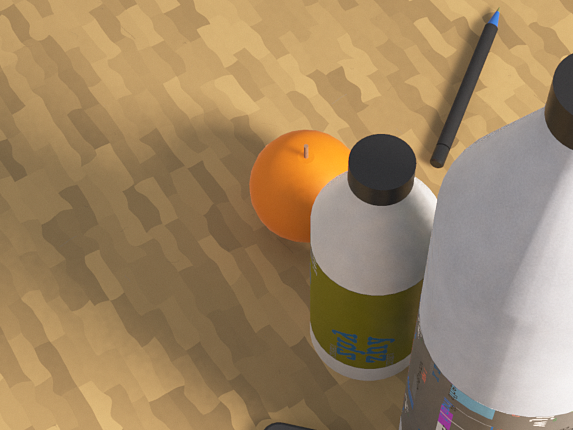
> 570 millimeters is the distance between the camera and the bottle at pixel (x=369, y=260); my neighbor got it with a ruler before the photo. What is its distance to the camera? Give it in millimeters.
570 millimeters
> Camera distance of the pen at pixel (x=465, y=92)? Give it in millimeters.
760 millimeters
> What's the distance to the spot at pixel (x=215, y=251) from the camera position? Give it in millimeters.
714 millimeters
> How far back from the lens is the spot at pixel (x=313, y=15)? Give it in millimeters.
806 millimeters
